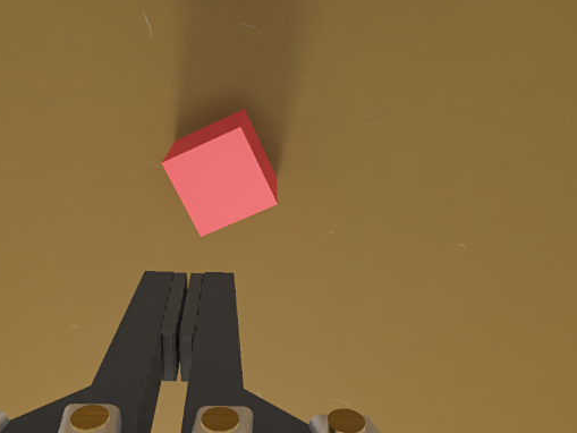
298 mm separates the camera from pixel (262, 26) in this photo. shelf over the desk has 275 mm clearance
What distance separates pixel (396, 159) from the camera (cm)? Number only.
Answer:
32.3
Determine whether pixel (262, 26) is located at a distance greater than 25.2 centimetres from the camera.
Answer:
yes
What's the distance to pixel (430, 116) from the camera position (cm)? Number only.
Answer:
31.6
